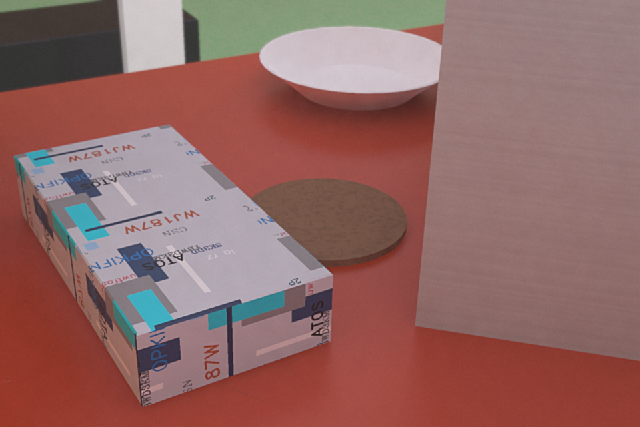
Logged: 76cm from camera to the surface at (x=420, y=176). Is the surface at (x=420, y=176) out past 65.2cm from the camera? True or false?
true

